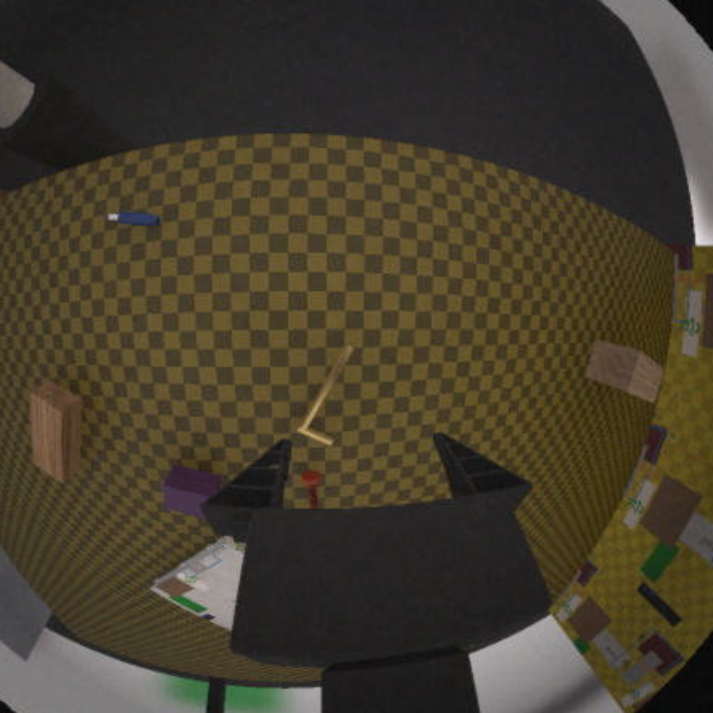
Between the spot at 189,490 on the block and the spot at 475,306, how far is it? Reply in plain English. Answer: A straight line from the spot at 189,490 on the block to the spot at 475,306 would be 25.7cm long.
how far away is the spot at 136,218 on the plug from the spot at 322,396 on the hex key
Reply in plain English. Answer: The Euclidean distance from the spot at 322,396 on the hex key to the spot at 136,218 on the plug measures 18.3cm.
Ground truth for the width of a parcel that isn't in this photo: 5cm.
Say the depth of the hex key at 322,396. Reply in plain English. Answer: In camera coordinates, the hex key at 322,396 has a depth of 20.7cm.
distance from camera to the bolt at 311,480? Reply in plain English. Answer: Relative to the camera, the bolt at 311,480 sits at a depth of 21.2cm.
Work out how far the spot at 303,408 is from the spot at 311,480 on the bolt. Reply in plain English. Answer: As the crow flies, the spot at 311,480 on the bolt to the spot at 303,408 is 5.7cm.
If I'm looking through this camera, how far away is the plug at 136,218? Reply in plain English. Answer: The distance between the lens and the plug at 136,218 is 14.8cm.
